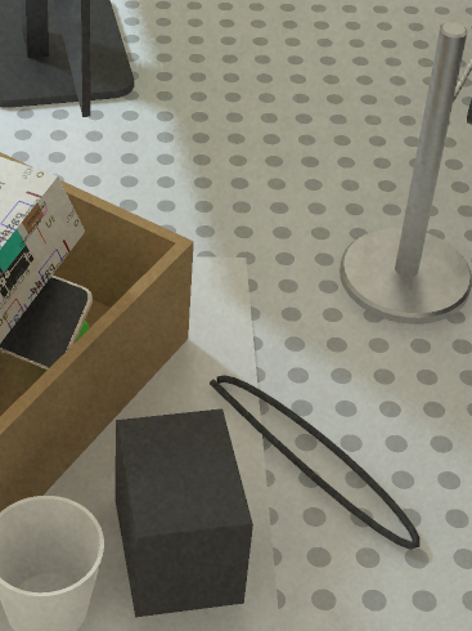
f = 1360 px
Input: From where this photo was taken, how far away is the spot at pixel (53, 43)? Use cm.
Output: Roughly 157.4 centimeters.
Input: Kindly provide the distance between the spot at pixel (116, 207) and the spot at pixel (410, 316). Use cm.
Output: Roughly 29.7 centimeters.
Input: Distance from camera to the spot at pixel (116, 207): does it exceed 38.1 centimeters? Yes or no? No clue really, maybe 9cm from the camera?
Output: Yes.
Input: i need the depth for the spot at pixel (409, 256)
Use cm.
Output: Roughly 129.8 centimeters.
